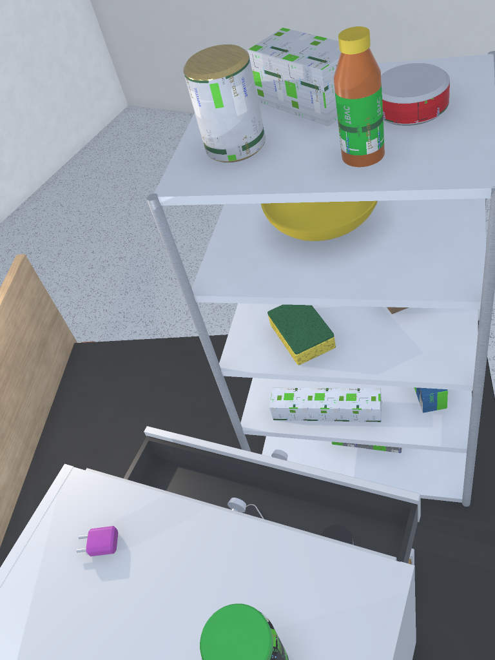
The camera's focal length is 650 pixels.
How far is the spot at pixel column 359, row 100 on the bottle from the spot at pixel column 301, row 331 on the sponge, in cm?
38.9
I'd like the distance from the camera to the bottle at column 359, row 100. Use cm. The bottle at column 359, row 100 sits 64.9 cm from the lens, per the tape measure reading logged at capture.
64.9
